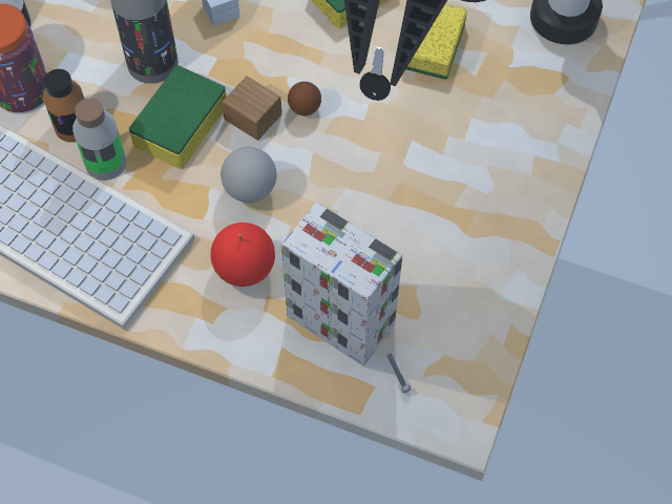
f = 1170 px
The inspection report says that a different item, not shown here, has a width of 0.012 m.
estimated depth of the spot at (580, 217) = 2.07 m
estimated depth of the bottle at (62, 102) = 1.29 m
